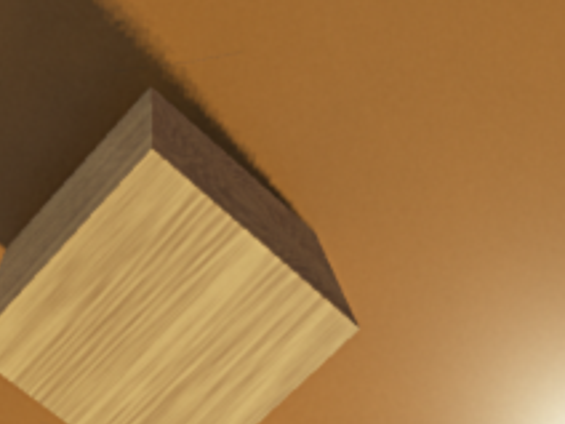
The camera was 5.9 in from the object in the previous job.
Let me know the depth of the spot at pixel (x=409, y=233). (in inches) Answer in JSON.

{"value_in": 10.5}

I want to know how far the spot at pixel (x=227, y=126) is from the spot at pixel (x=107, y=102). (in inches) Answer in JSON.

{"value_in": 1.2}

